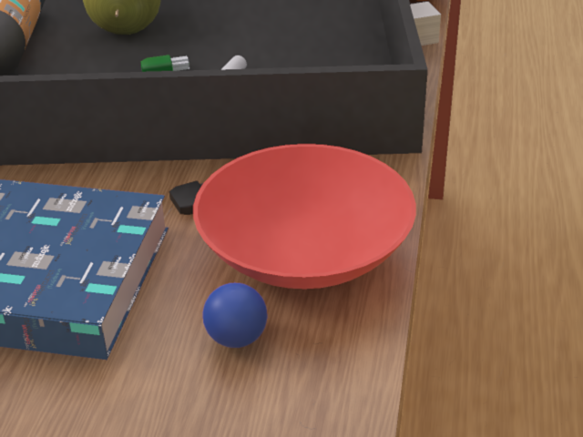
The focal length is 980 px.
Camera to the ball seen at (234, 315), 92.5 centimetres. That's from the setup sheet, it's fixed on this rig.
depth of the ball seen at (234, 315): 92.5 centimetres
